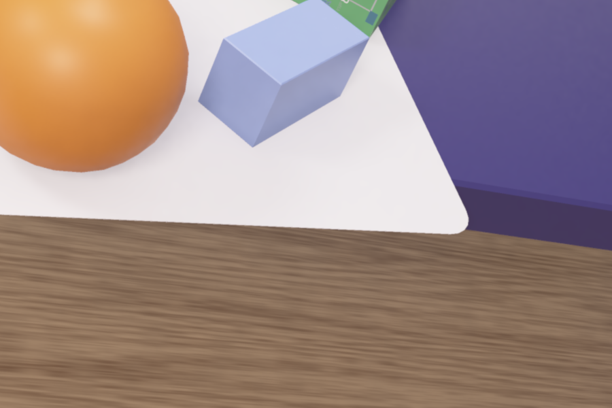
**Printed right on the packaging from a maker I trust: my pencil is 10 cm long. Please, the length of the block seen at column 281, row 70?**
About 7.4 cm.

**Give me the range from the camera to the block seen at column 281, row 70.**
About 44.6 cm.

